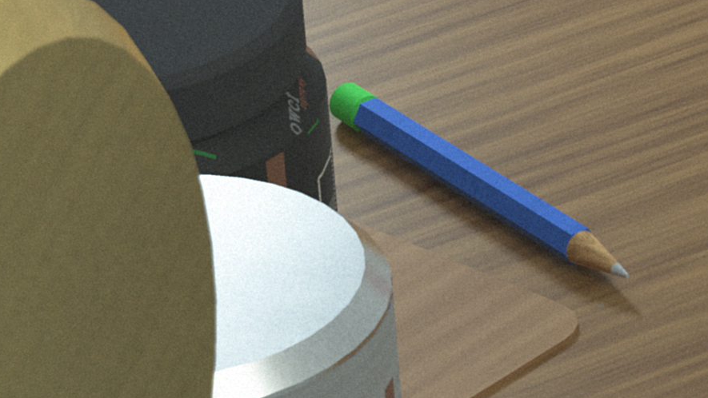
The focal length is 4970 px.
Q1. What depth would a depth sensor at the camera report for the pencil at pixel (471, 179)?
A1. 40.4 inches

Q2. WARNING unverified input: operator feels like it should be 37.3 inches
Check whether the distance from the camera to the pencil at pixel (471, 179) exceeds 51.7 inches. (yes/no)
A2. No

